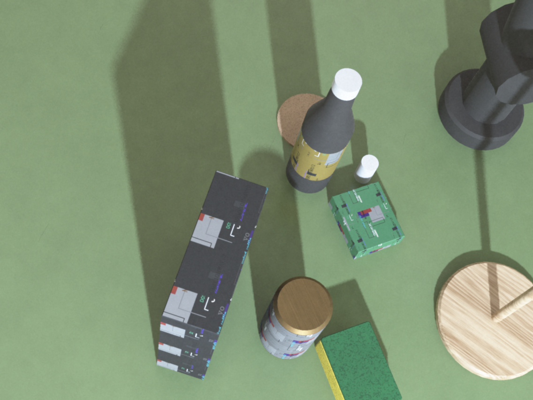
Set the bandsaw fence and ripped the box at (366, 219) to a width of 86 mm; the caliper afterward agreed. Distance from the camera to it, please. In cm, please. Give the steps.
Actual size ≈ 8.6 cm, as given
Opposite edges: (340, 231), (391, 208)
Size in pixels = √((391 − 340)² + (231 − 208)²) = 56 px
Focal length ≈ 810 px
Depth = focal length × actual size ÷ size in pixels = 810 × 8.6 ÷ 56 = 124.4 cm
